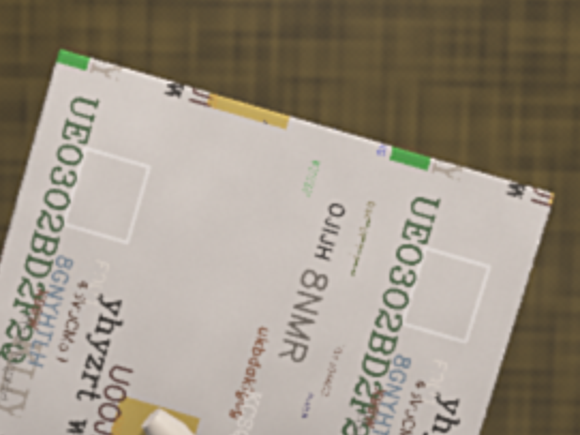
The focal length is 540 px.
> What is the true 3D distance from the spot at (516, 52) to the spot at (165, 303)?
Around 5.4 inches.
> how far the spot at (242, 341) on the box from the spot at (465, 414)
I'd say 2.5 inches.
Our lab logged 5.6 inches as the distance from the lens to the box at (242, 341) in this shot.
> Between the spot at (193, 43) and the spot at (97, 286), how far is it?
Straight line: 3.3 inches.
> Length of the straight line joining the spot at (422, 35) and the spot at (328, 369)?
It comes to 4.3 inches.
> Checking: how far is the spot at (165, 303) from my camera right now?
5.4 inches from the camera.
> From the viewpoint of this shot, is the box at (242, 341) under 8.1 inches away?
yes
